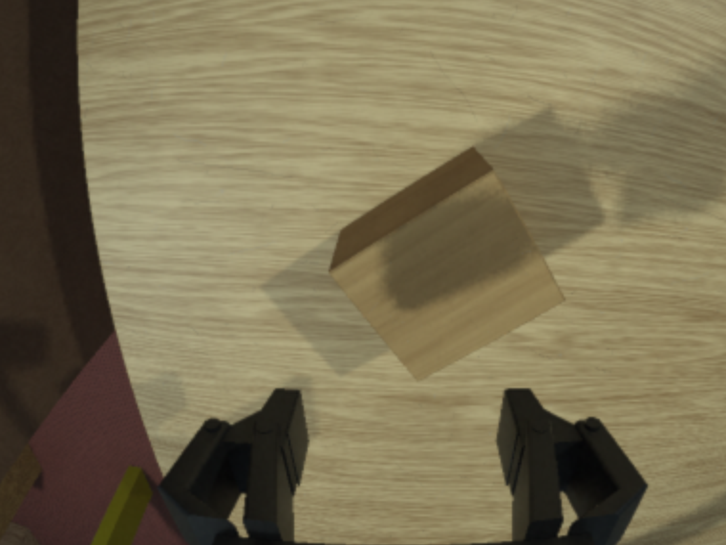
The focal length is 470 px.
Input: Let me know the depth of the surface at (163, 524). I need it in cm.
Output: 144.3 cm.
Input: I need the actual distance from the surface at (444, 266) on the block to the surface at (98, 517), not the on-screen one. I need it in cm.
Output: 194.3 cm.
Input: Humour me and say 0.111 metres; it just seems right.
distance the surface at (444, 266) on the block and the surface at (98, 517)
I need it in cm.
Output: 194.3 cm.
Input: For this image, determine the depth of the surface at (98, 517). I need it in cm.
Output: 147.8 cm.
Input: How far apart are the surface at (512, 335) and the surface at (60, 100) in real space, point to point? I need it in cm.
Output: 68.4 cm.
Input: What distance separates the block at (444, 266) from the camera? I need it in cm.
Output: 17.1 cm.
